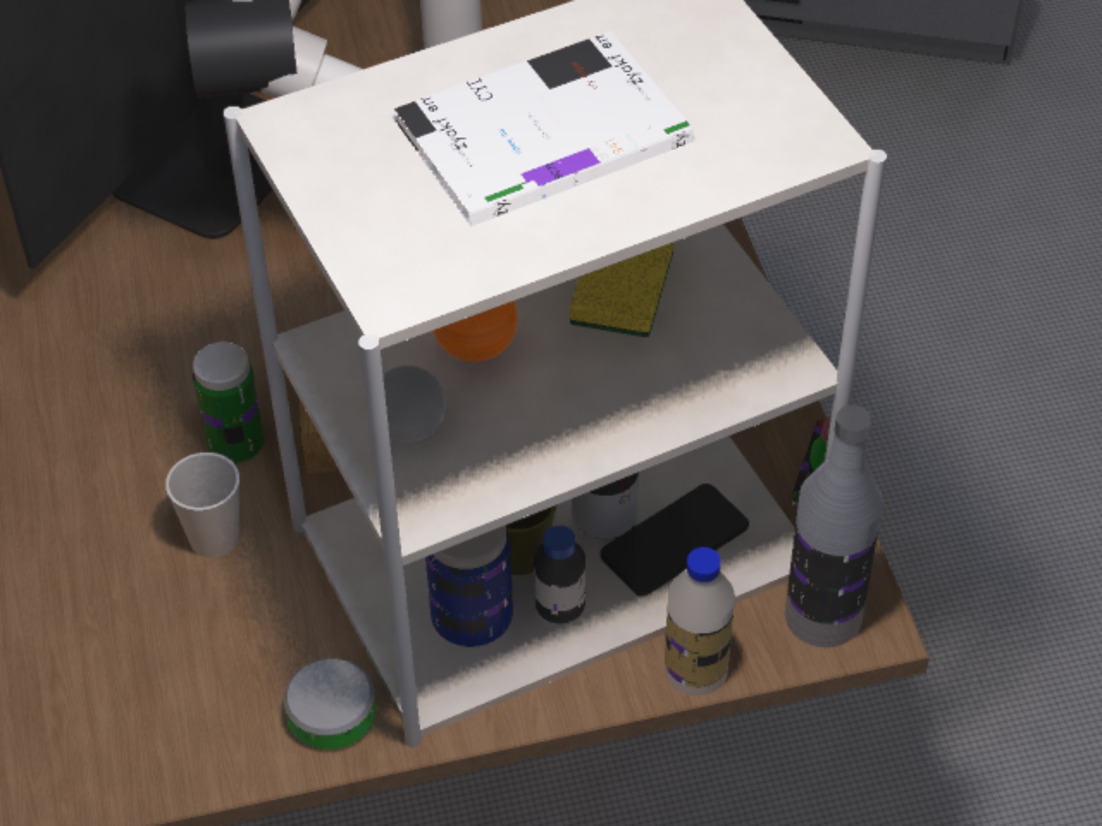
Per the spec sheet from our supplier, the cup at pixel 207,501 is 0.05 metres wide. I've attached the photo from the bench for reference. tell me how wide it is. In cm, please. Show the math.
Actual size: about 5.0 cm (given)
No estimate is needed, so the answer is 5.0 cm.
